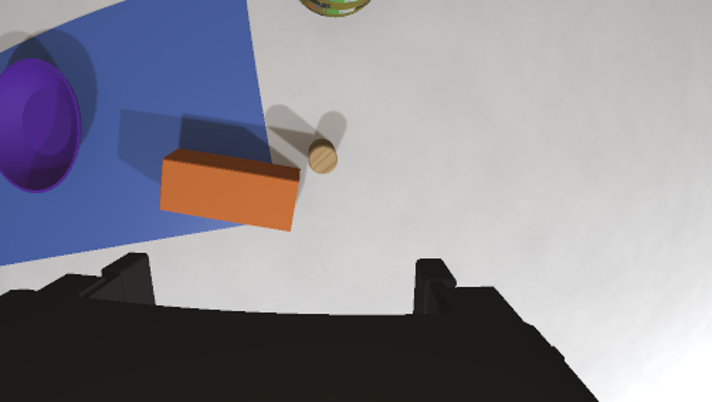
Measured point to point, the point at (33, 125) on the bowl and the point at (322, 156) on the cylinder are 29.7 centimeters apart.
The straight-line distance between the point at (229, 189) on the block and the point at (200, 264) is 11.1 centimeters.
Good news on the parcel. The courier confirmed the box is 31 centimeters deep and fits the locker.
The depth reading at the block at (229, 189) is 30.7 centimeters.
